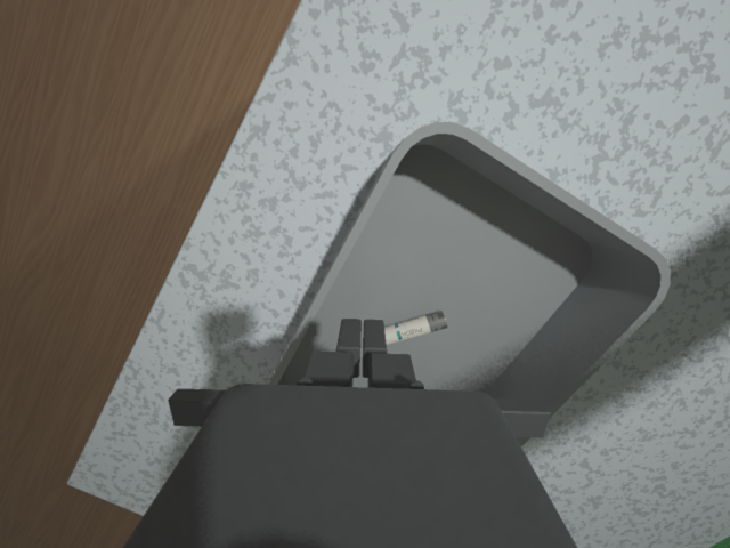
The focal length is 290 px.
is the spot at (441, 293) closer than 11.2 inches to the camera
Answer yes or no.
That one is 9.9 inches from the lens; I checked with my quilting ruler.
Yes.
